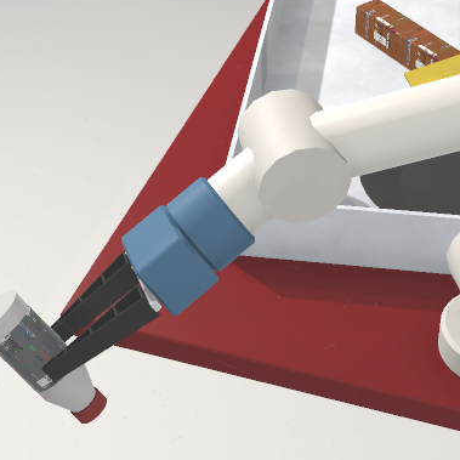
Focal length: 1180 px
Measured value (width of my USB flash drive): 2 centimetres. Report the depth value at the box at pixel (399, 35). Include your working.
Real span ≈ 5.2 cm
Edges: (391, 57), (414, 22)
Apparent span = √((414 − 391)² + (57 − 22)²) = 42 px
Depth = focal length × real span ÷ apparent span = 1180 × 5.2 ÷ 42 = 146.1 cm
